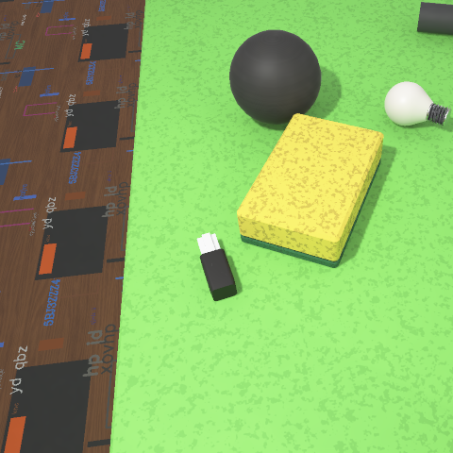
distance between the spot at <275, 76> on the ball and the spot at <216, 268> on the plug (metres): 0.14
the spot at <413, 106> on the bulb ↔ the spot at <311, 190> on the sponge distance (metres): 0.11
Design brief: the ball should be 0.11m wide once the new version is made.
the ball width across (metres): 0.06
